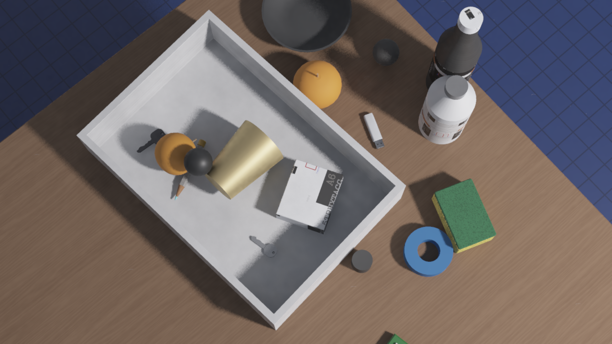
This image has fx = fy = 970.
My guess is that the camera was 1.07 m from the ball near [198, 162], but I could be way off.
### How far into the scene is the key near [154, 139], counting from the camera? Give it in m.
1.41 m

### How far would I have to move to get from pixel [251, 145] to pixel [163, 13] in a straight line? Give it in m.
1.02 m

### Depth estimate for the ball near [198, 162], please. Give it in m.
1.31 m

